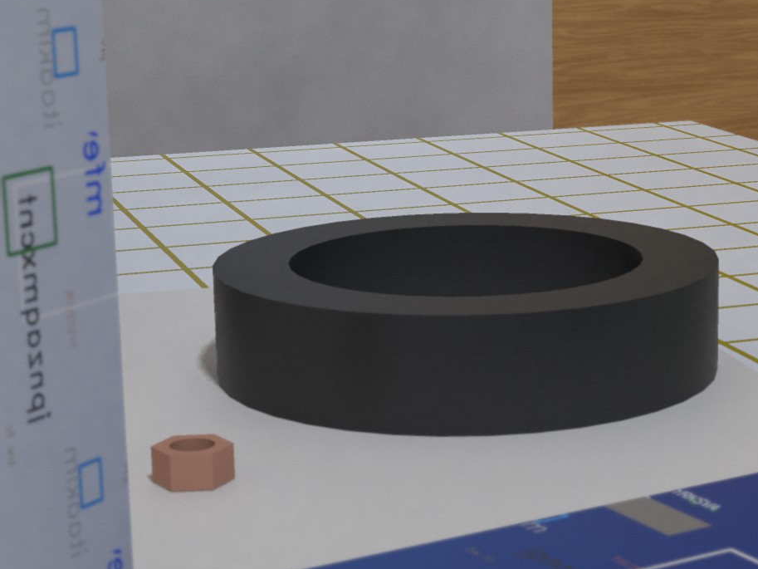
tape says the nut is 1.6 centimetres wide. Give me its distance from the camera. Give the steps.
Real span: about 1.6 cm (your figure)
Edge pixels: (152, 464), (233, 461)
Span in pixels = sqrt((233 - 152)^2 + (464 - 461)^2) = 81 px
Focal length: about 2120 px
Depth = focal length * real span / span in pixels = 2120 * 1.6 / 81 = 41.9 cm
